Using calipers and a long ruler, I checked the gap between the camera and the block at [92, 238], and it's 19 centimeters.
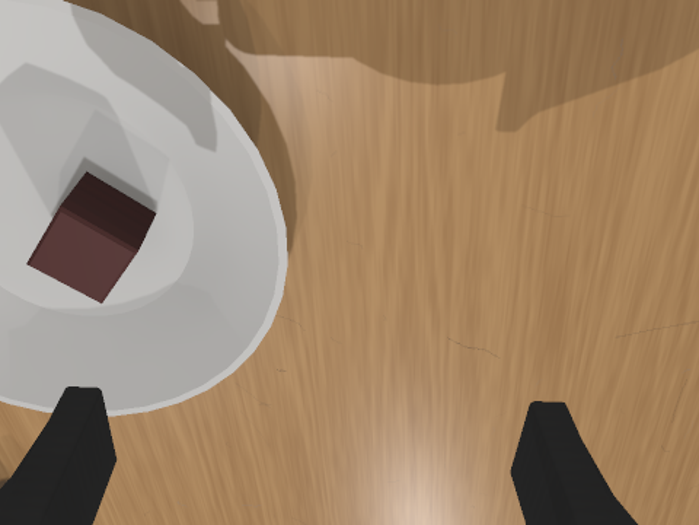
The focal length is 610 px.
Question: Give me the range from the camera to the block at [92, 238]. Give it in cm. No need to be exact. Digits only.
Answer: 19

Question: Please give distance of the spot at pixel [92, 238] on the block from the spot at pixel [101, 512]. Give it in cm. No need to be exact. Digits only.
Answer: 20

